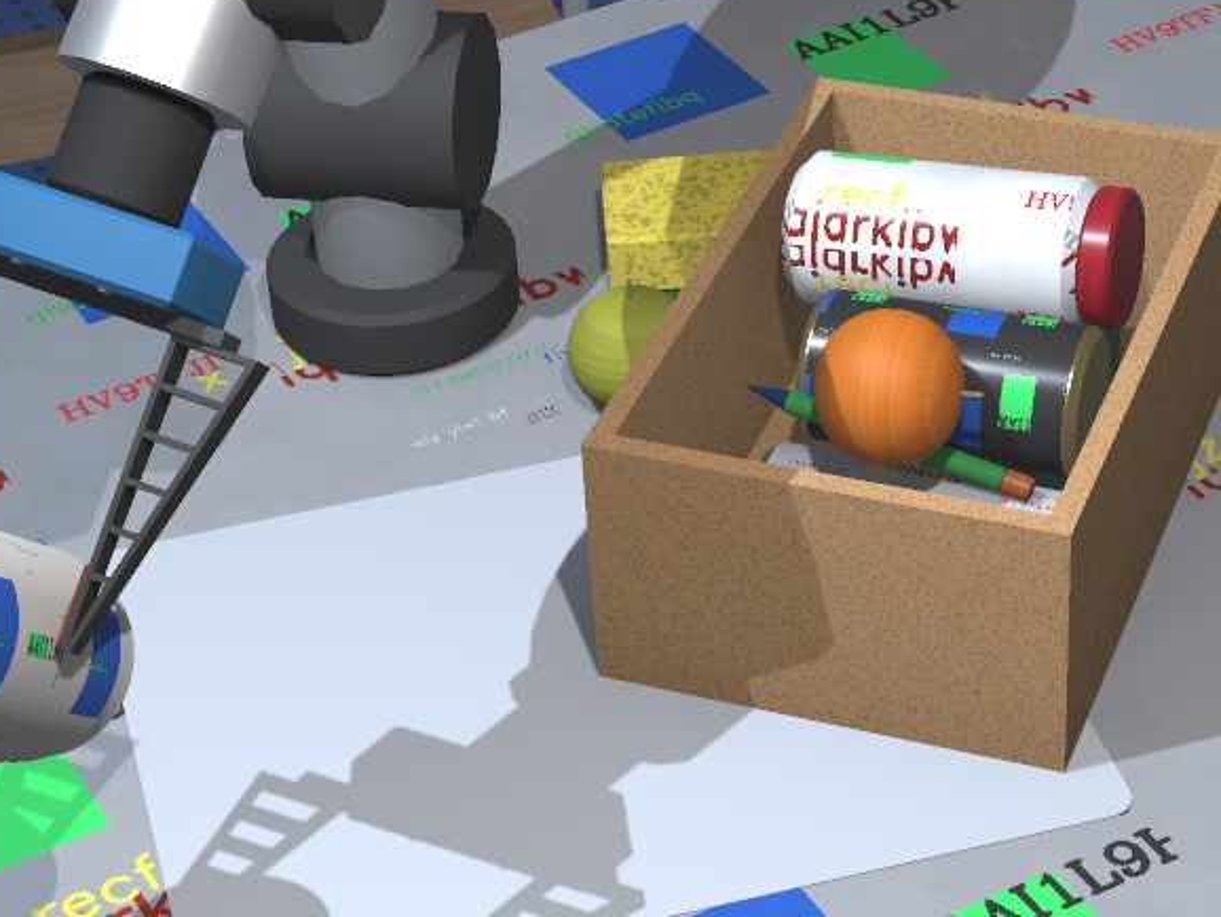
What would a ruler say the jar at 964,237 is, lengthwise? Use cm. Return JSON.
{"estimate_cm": 15}

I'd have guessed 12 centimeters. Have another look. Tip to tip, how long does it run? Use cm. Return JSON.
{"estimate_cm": 15}

